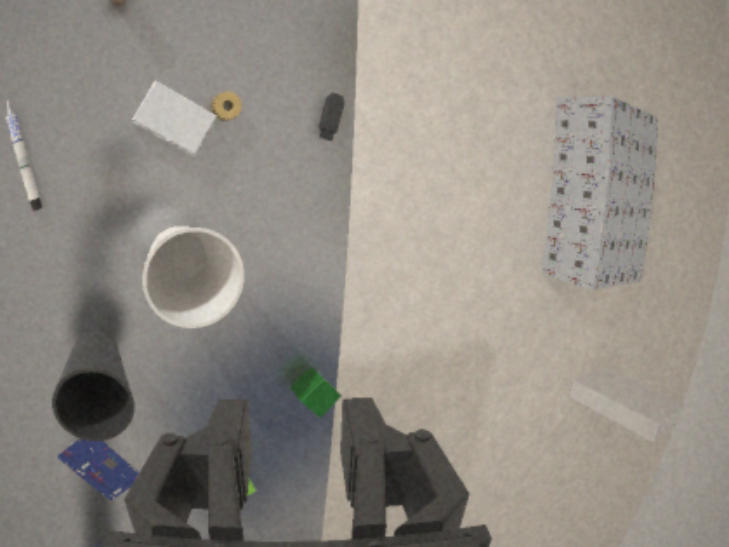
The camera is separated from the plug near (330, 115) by 17.3 in.
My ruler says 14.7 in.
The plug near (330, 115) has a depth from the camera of 14.7 in.
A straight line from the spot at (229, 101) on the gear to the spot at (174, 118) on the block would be 1.8 in long.
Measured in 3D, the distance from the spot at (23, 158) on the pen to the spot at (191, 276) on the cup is 6.4 in.
